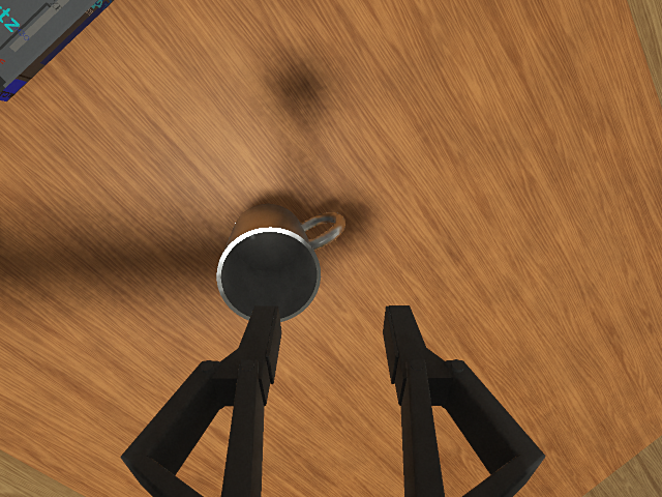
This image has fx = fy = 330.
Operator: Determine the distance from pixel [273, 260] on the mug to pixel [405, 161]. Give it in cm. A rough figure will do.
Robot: 18 centimeters
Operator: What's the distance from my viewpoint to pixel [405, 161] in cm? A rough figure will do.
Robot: 36 centimeters
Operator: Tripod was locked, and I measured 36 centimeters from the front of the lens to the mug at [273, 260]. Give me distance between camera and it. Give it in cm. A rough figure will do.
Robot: 36 centimeters
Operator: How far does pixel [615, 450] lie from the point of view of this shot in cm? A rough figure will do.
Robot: 57 centimeters
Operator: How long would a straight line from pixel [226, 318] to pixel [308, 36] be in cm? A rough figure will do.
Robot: 30 centimeters
